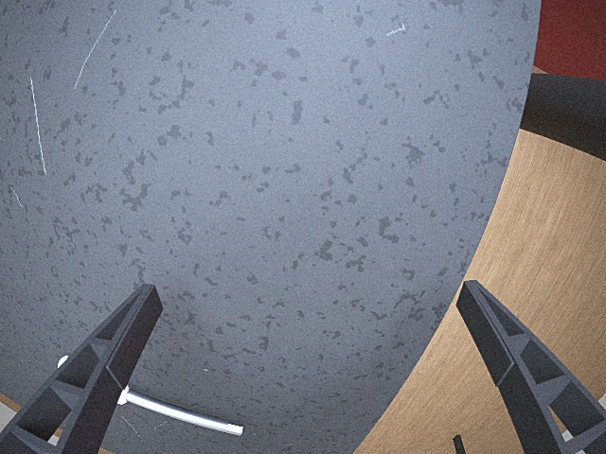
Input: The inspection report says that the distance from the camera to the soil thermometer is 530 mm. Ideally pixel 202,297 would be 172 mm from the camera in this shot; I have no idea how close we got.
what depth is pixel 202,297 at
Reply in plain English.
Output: In camera coordinates, pixel 202,297 has a depth of 126 mm.
